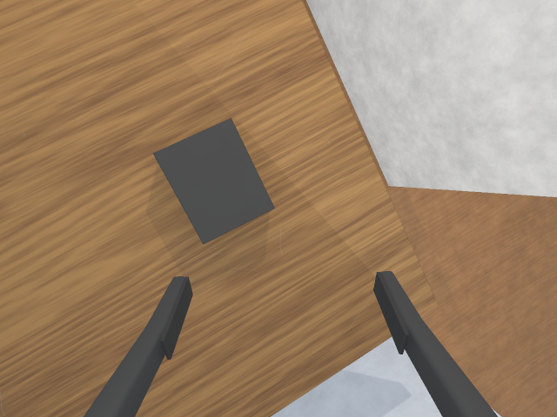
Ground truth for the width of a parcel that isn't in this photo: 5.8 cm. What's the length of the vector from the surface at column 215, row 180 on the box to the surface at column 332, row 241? Around 16.5 cm.
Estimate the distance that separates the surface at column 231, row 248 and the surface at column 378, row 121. Around 73.2 cm.
